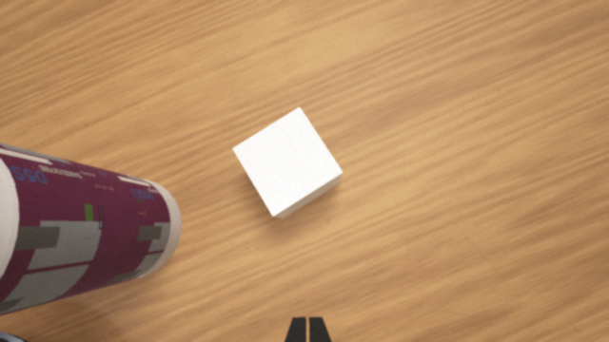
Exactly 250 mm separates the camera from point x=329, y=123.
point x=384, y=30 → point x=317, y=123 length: 92 mm
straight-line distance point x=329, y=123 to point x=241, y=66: 85 mm
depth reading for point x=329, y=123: 250 mm
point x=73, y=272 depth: 147 mm
